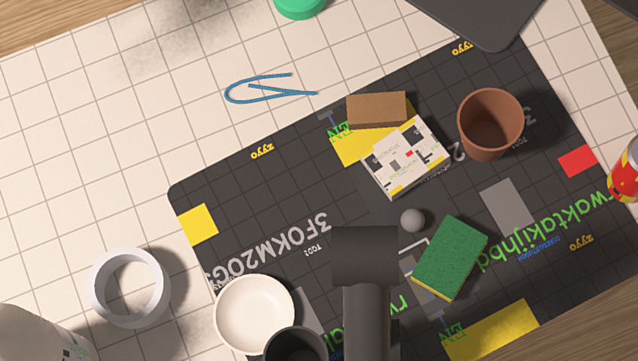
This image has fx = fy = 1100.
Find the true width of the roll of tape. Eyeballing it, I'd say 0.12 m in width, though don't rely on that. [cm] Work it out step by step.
Distance ≈ 135.5 cm
Endpoints: (98, 258), (158, 318)
Size in pixels = √((158 - 98)² + (318 - 258)²) = 85 px
Real size = distance · size in pixels / focal length = 135.5 · 85 / 1100 = 10.5 cm
